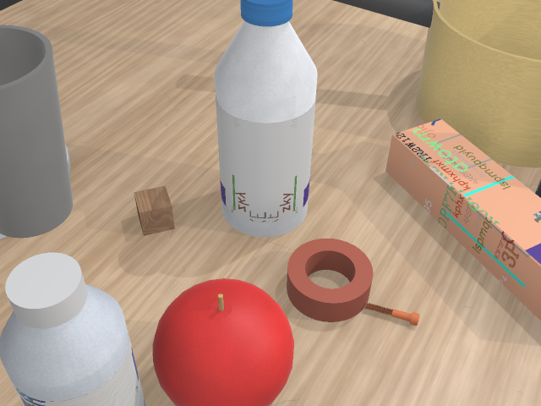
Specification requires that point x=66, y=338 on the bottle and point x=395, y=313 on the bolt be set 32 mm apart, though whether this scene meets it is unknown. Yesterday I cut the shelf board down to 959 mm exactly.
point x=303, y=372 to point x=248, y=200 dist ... 121 mm
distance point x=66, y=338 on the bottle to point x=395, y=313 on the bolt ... 207 mm
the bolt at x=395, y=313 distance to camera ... 381 mm
